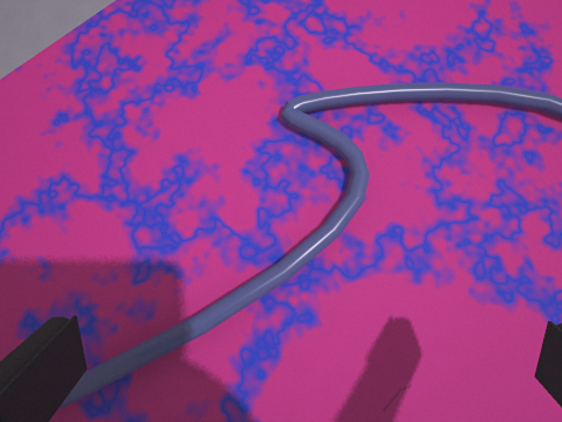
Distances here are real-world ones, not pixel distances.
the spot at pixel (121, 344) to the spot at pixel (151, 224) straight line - 4.1 centimetres
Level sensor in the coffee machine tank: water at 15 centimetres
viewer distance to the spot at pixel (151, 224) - 13 centimetres
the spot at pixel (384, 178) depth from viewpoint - 14 centimetres
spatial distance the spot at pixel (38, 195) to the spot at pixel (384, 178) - 12.8 centimetres
